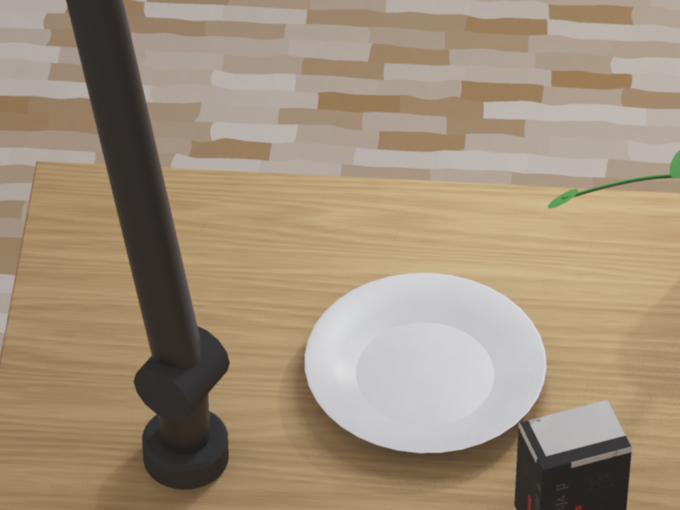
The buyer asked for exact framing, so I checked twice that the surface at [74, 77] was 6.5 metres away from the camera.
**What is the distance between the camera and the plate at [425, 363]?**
4.8 metres

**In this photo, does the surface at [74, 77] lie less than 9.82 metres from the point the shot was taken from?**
yes

